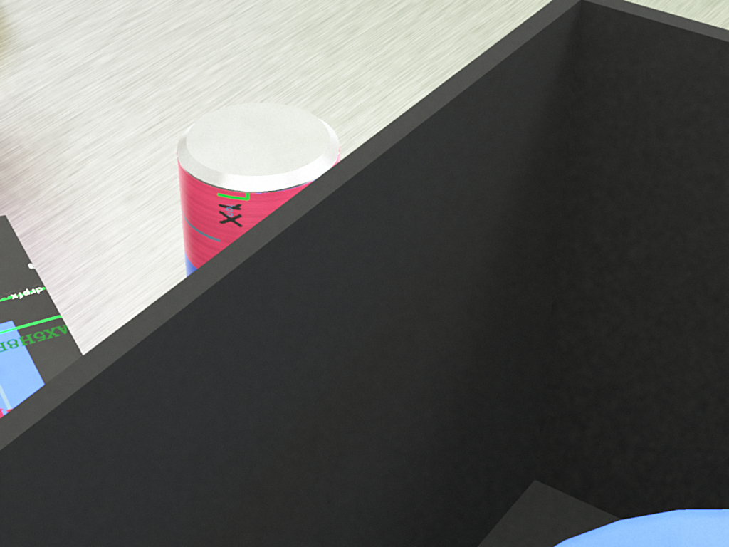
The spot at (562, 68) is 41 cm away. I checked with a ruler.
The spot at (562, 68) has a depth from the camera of 41 cm.
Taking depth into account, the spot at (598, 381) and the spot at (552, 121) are 9 cm apart.
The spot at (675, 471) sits 47 cm from the camera.
